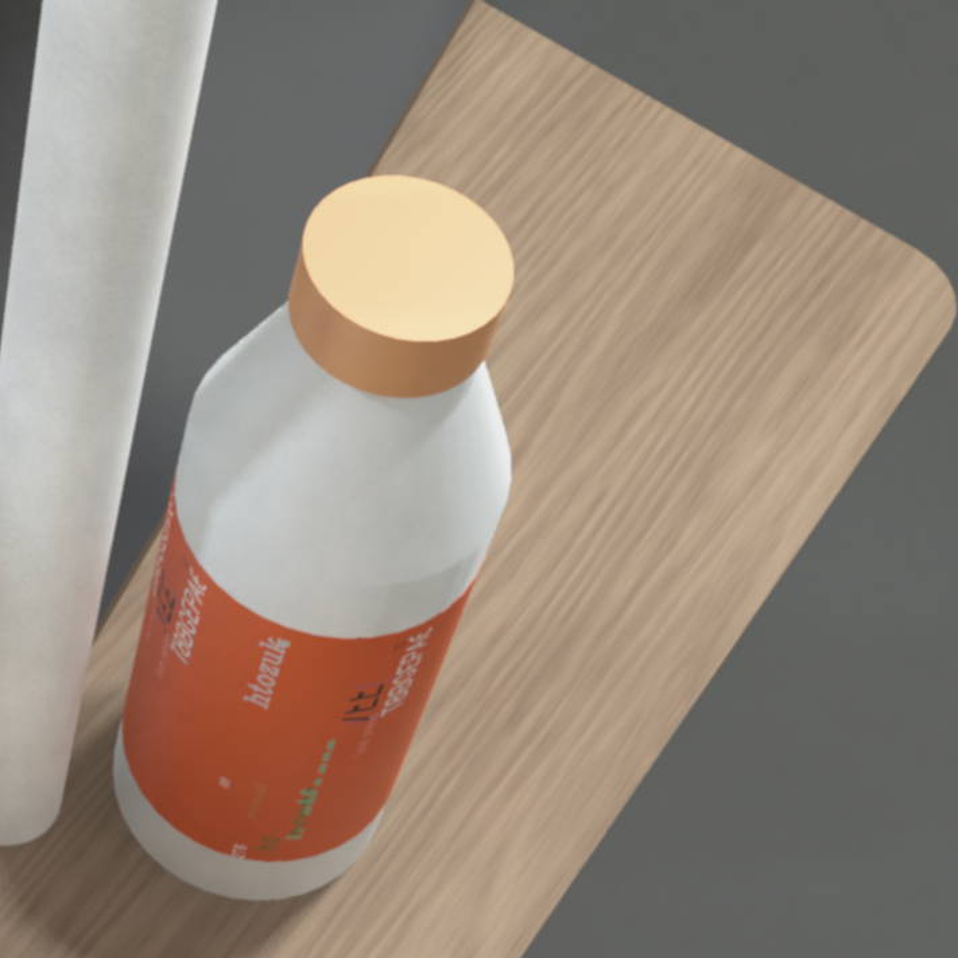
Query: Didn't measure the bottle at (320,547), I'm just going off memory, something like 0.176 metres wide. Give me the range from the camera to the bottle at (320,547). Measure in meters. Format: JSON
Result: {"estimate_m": 0.401}
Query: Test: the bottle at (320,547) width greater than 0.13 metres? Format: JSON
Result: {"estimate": false}
